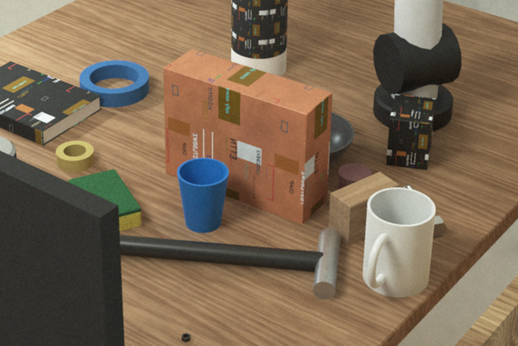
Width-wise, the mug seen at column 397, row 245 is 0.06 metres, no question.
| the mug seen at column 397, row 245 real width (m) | 0.06 |
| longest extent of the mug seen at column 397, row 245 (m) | 0.1 |
